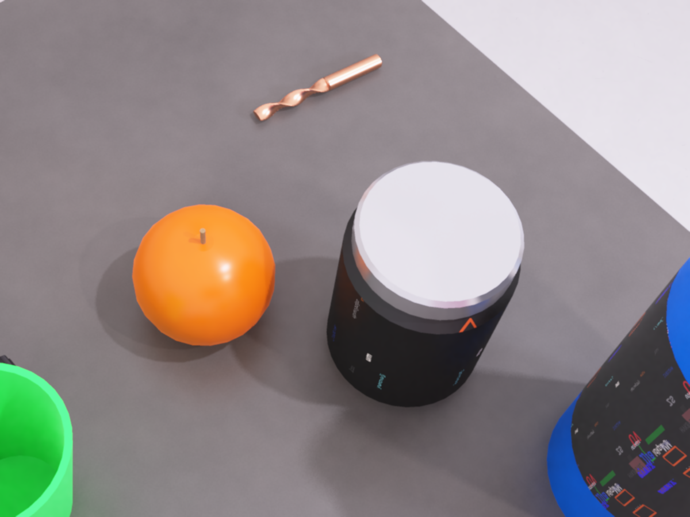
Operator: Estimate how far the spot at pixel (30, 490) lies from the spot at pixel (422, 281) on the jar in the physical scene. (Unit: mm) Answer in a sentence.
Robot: The distance is about 204 mm.
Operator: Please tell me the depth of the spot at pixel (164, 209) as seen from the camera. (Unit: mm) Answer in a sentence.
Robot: It's about 537 mm away.
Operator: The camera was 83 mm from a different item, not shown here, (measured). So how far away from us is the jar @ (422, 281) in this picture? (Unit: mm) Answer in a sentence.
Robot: I'd estimate 404 mm.
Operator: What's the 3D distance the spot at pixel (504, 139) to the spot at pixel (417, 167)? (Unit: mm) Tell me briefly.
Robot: Estimated: 167 mm.
